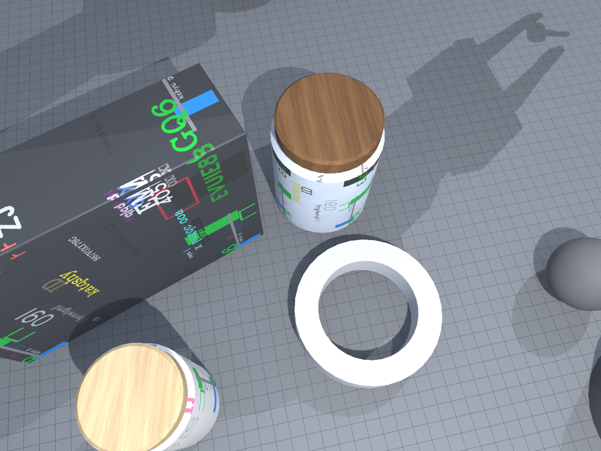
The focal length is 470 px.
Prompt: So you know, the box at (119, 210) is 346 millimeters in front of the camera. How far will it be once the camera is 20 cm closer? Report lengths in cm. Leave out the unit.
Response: 14.6

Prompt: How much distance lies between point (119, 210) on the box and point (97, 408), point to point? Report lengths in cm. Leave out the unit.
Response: 14

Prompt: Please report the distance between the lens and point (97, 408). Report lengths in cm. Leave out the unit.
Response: 32.3

